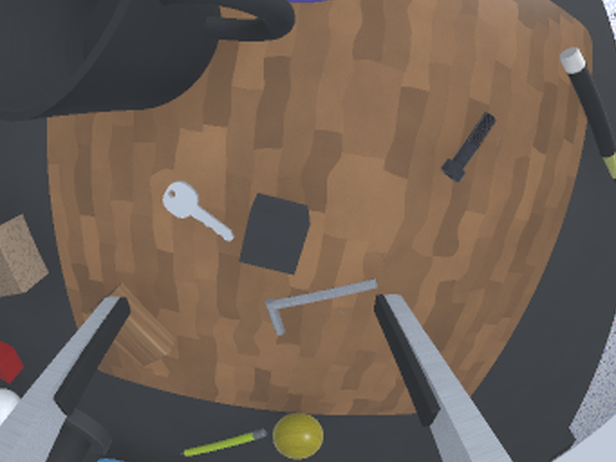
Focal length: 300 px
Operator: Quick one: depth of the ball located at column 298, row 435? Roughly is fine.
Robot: 19 cm.
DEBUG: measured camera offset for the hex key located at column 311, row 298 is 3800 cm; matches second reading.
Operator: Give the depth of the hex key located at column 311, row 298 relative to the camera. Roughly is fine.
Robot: I think there's been a mix-up: it looks like 17 cm, not 3800 cm.
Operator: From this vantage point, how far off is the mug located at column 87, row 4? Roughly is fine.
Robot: 9 cm.
